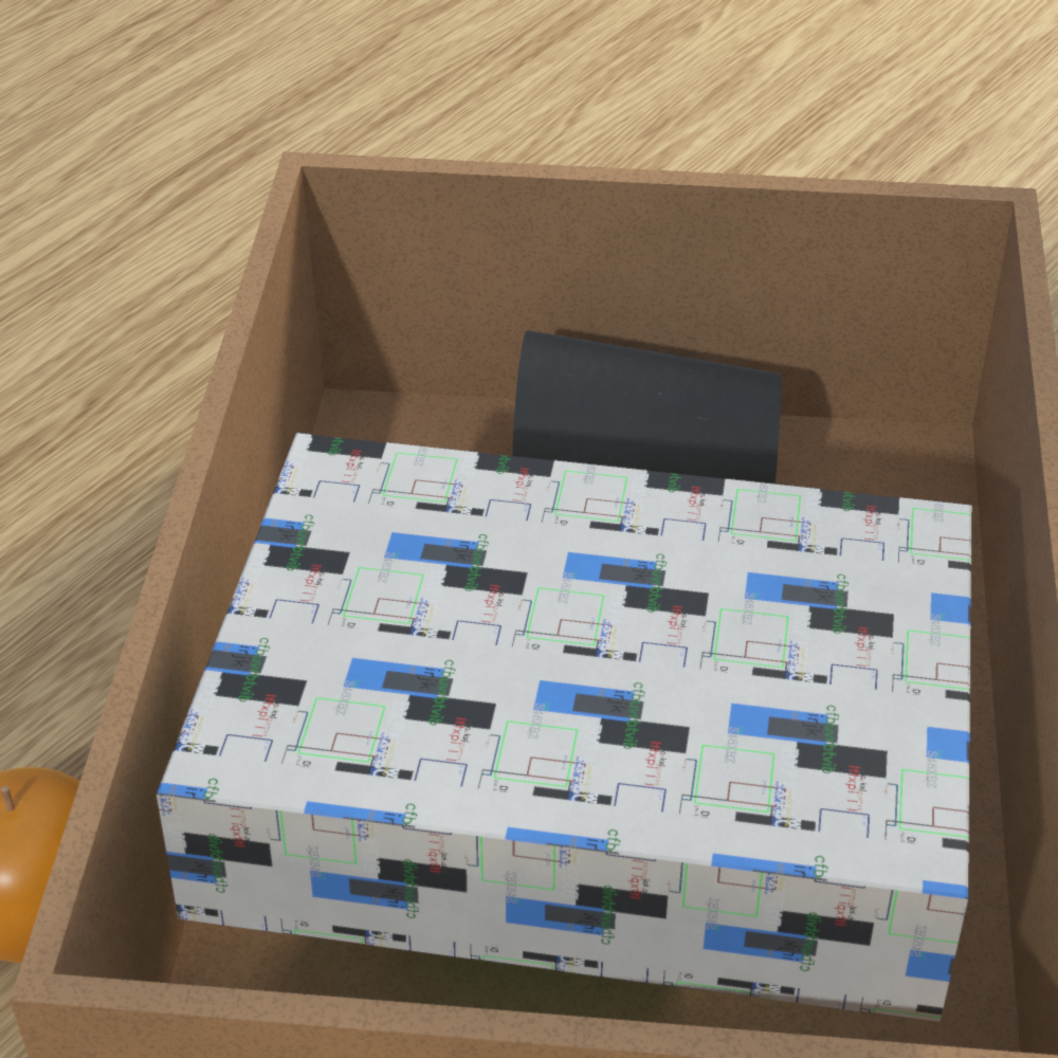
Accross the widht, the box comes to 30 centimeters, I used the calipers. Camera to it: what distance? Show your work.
Real size = 30.0 cm (given)
Opposite edges: (208, 662), (968, 765)
Size in the image = √((968 − 208)² + (765 − 662)²) = 767 px
Focal length ≈ 2090 px
Distance from the camera = focal length × real size ÷ size in the image = 2090 × 30.0 ÷ 767 = 81.7 cm
